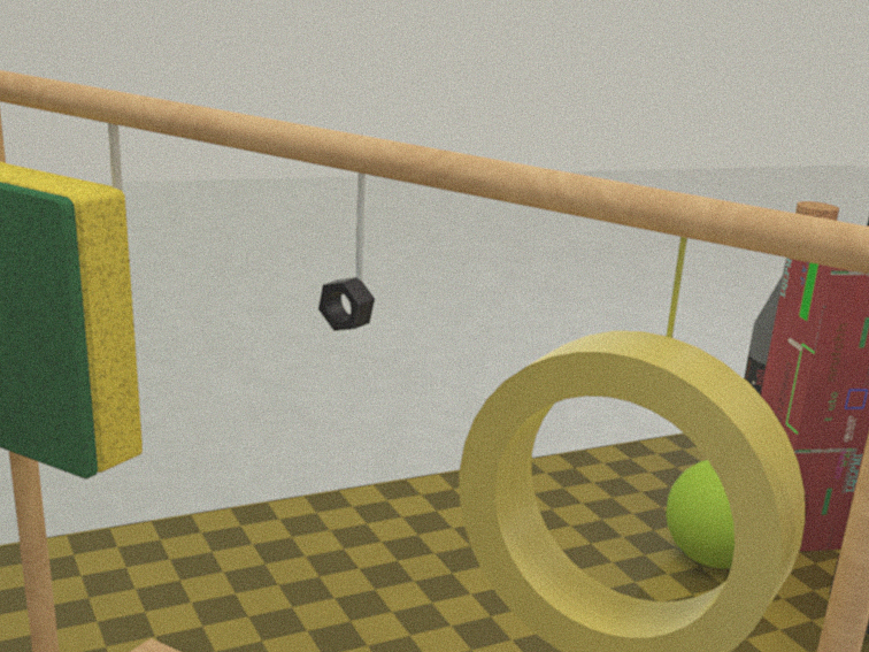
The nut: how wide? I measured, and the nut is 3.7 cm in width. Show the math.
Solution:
True span = 3.7 cm (given)
There's nothing to calculate: the width is 3.7 cm.
